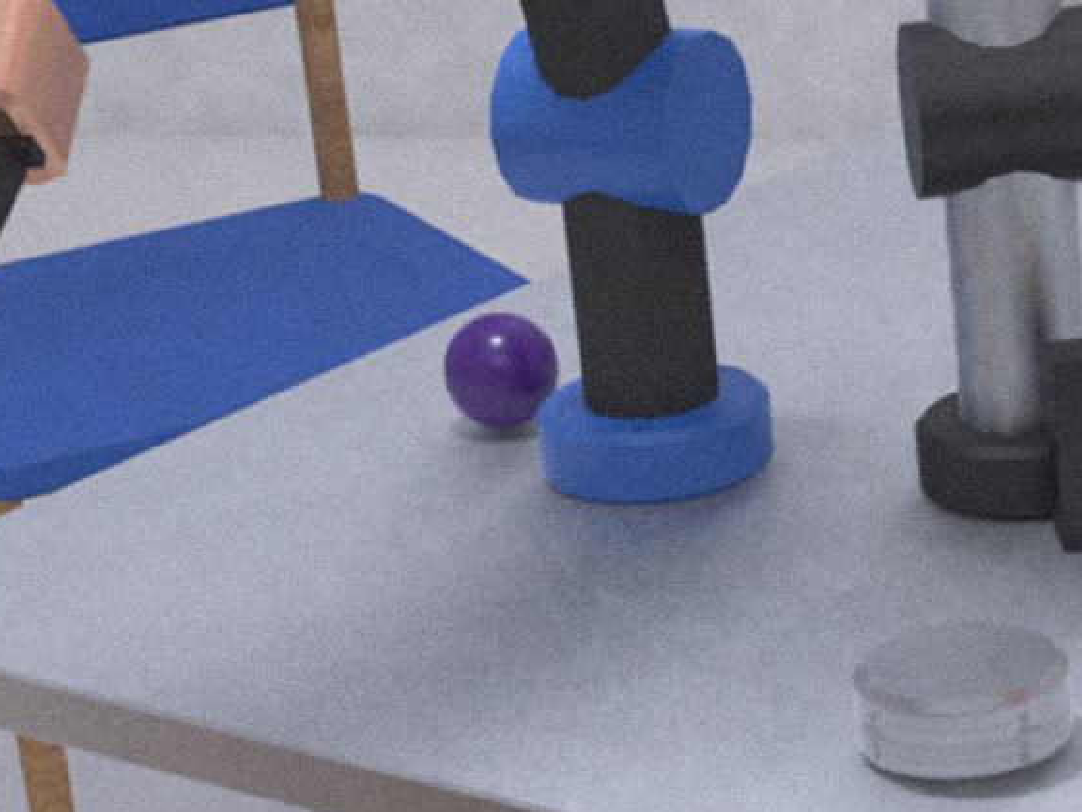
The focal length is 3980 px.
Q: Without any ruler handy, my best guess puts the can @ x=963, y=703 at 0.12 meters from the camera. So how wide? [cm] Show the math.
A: Distance: about 153.2 cm
Edges: (857, 711), (1070, 693)
Apparent size = sqrt((1070 - 857)^2 + (711 - 693)^2) = 214 px
True size = distance * apparent size / focal length = 153.2 * 214 / 3980 = 8.2 cm
